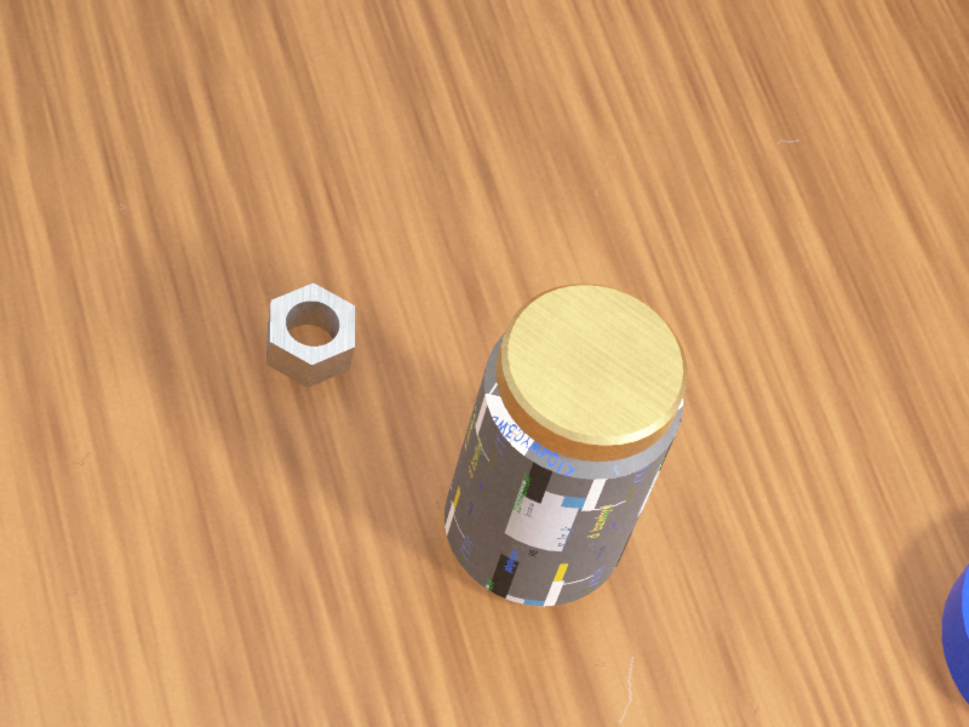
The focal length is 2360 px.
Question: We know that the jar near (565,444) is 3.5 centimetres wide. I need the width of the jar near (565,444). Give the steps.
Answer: Real size = 3.5 cm (as stated)
Answer: 3.5 cm
